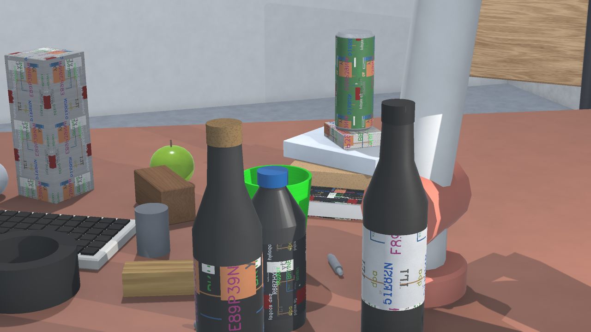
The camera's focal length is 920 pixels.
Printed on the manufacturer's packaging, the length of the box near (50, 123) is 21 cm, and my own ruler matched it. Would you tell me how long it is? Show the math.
Real span = 21.0 cm (as stated)
There's nothing to calculate: the length is 21.0 cm.
